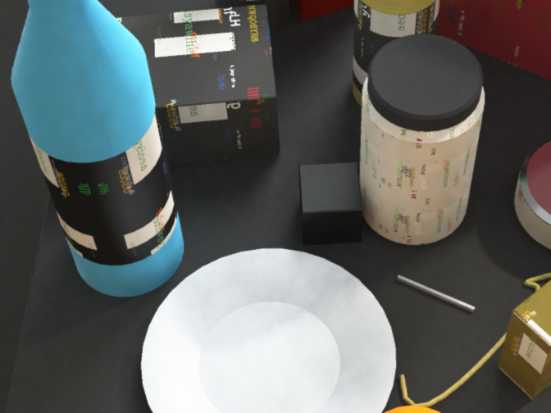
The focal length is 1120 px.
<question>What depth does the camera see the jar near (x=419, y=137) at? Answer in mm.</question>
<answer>674</answer>
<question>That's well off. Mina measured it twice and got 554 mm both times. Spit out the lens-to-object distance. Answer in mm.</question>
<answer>554</answer>
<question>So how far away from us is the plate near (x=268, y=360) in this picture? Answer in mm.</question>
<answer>594</answer>
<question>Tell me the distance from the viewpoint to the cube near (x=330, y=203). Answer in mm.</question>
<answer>614</answer>
